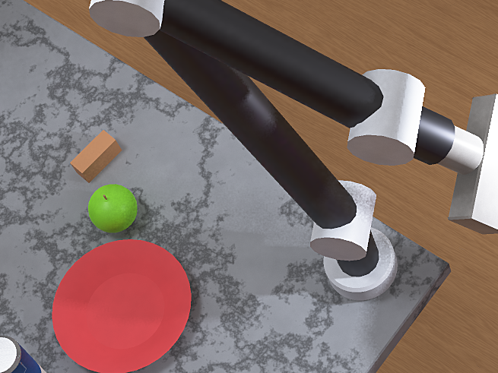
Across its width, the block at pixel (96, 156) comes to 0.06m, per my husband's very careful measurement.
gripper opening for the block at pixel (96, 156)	0.06m
